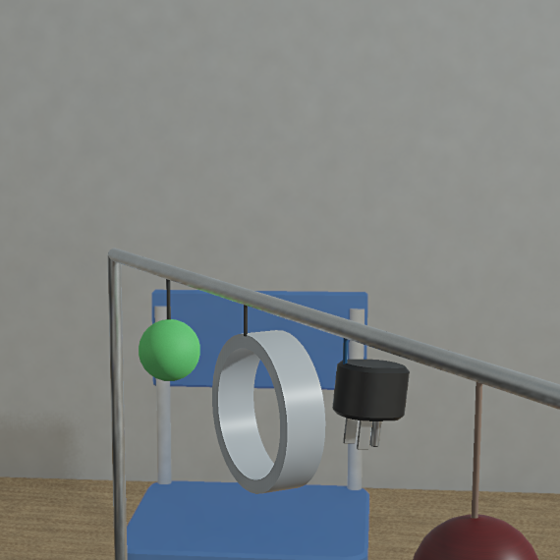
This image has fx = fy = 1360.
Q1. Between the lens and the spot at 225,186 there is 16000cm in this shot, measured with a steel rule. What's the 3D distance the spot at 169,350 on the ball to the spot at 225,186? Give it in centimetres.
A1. 328.3cm

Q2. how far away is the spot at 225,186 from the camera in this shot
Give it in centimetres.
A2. I think there's been a mix-up: it looks like 411.9cm, not 16000cm.

